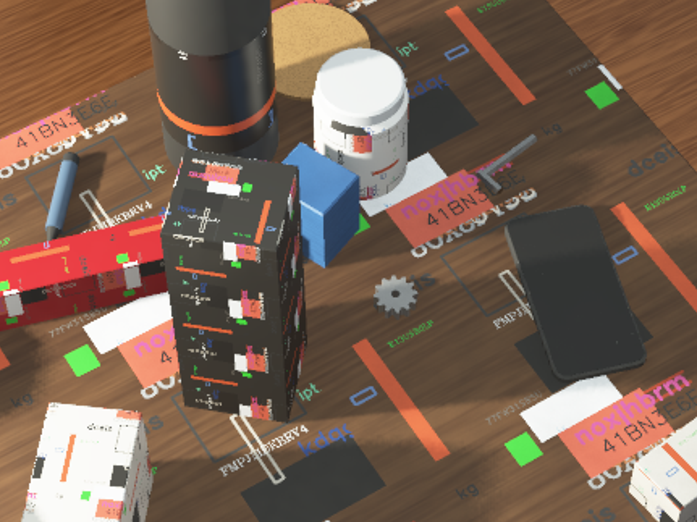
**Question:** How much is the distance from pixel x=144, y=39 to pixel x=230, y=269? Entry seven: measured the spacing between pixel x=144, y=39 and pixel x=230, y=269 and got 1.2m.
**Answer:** 1.2m.

